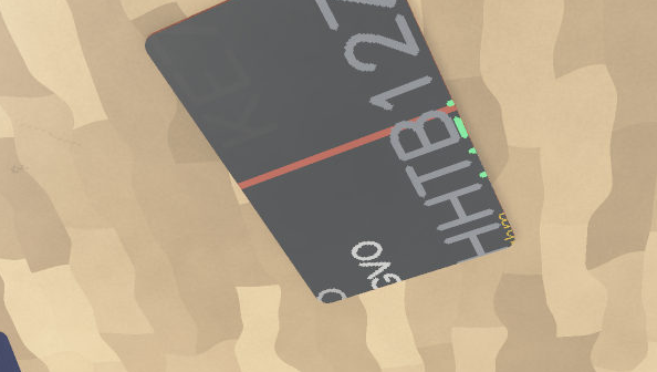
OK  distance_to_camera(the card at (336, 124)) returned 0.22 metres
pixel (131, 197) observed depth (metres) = 0.24
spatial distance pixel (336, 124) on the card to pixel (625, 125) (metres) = 0.07
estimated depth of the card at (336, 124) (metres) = 0.22
